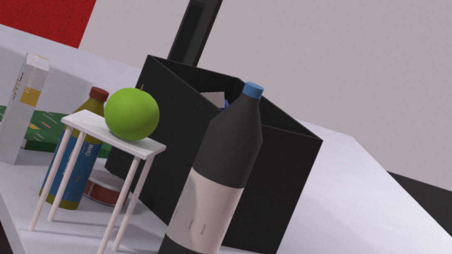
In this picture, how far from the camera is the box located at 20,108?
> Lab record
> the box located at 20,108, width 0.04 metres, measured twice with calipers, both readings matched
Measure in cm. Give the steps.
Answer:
True span = 4.0 cm (given)
Edges: (7, 103), (33, 113)
Span in pixels = sqrt((33 - 7)^2 + (113 - 103)^2) = 28 px
Focal length: about 1870 px
Depth = focal length * true span / span in pixels = 1870 * 4.0 / 28 = 267.1 cm
